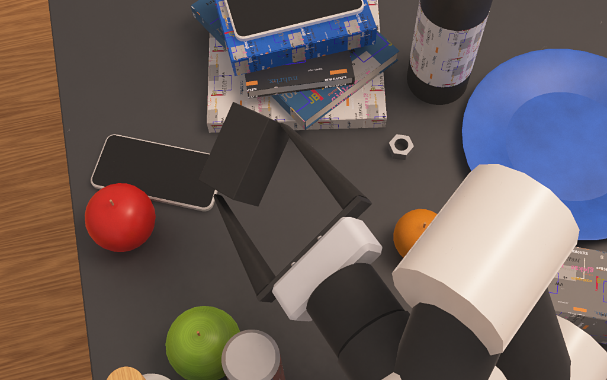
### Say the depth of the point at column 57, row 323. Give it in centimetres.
I'd say 152.5 centimetres.

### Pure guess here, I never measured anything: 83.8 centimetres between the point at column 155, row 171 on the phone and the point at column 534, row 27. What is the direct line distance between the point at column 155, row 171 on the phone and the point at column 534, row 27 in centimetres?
Close to 51.3 centimetres.

